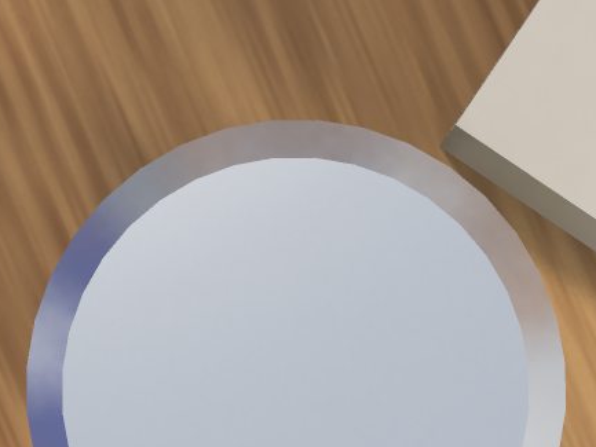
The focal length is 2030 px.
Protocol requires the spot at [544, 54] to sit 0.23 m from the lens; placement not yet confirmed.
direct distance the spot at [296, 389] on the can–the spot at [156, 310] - 0.016 m
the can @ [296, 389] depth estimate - 0.195 m
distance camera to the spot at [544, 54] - 0.29 m
